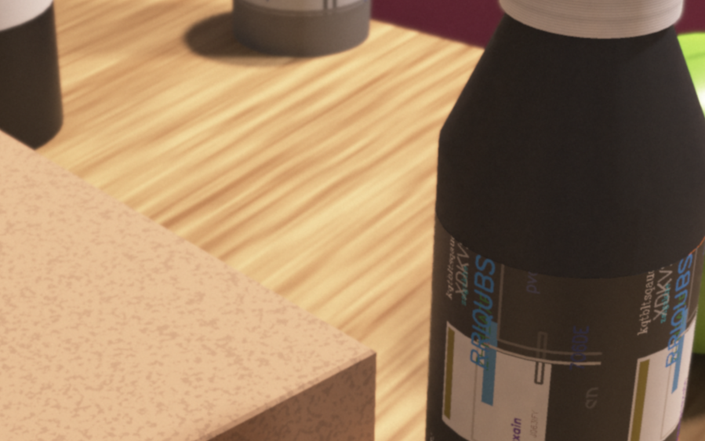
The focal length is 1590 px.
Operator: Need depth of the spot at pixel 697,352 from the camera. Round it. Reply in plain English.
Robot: The camera depth at the spot at pixel 697,352 is 14 in.
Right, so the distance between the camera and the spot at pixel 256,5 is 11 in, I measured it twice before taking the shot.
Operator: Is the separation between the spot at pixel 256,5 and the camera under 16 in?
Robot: yes
